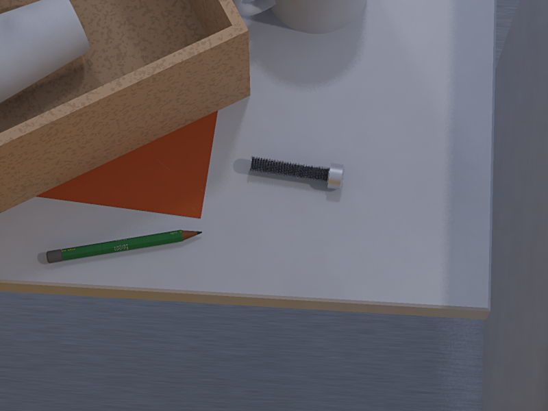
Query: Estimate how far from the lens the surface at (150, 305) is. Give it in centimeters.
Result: 210.2 centimetres
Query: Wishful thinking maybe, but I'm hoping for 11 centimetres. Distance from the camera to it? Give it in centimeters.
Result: 210.2 centimetres
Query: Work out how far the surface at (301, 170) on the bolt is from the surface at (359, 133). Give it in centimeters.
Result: 5.8 centimetres
